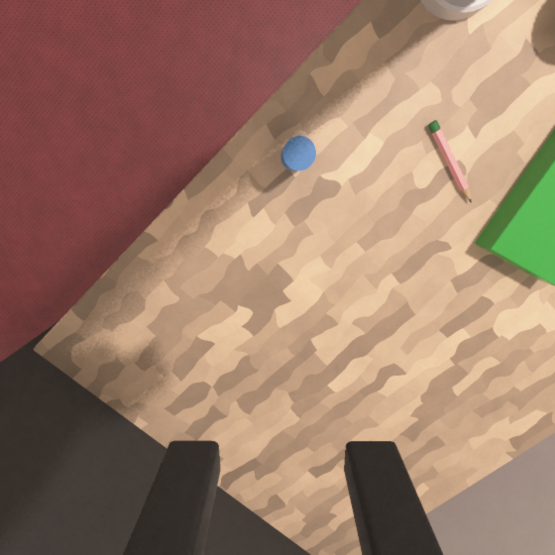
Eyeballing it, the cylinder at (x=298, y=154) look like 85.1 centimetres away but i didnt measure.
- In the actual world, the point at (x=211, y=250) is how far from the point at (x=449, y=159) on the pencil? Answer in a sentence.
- It's about 28.7 centimetres.
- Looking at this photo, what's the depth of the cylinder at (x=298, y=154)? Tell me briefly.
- Looks like 29.6 centimetres.
